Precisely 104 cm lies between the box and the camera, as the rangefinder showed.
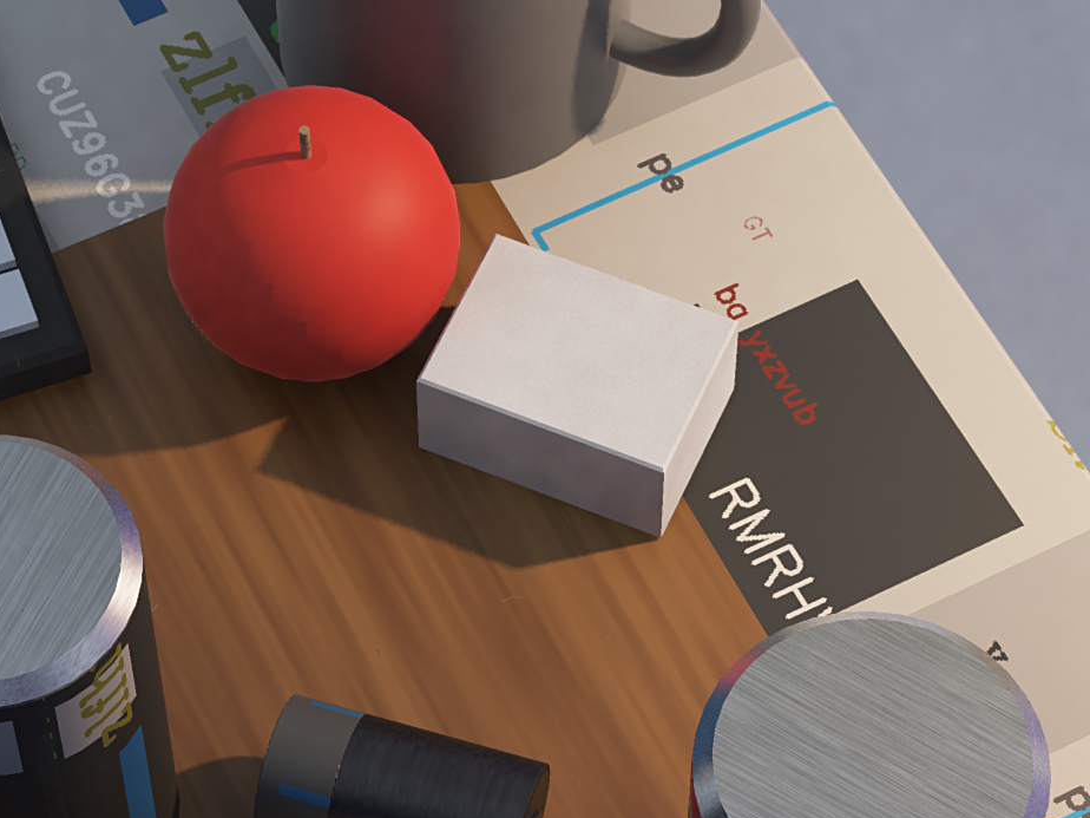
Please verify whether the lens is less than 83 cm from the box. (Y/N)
N

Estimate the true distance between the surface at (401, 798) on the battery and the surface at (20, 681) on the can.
12 cm

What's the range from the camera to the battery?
98 cm

